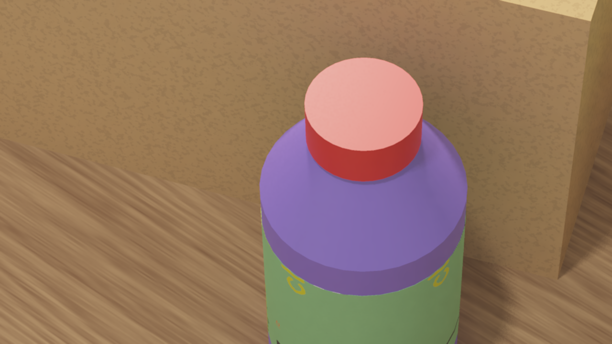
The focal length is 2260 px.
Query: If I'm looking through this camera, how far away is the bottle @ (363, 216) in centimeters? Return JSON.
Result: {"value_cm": 58}
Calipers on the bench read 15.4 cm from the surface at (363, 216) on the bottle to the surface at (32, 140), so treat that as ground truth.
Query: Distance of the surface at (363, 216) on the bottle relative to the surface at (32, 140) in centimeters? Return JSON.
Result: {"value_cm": 15.4}
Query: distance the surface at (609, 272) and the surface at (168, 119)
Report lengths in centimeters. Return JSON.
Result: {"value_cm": 13.1}
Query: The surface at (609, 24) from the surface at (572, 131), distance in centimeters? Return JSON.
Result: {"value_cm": 3.6}
